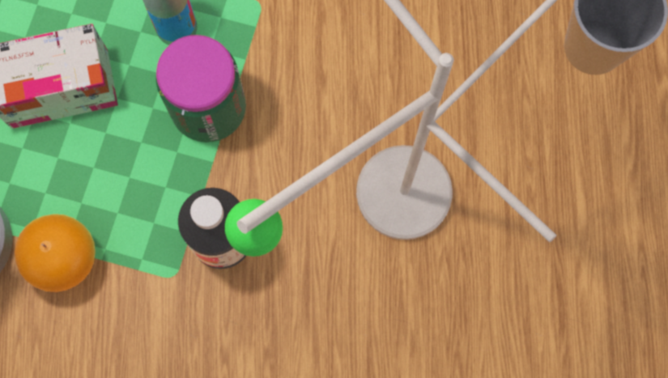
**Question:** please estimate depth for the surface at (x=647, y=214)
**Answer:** around 42.9 in

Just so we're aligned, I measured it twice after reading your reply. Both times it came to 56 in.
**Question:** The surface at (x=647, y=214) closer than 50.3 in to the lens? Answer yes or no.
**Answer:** no

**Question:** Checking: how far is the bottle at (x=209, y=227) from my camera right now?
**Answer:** around 48.6 in

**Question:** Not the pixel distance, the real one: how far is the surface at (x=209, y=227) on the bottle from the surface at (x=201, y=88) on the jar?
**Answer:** around 7.5 in

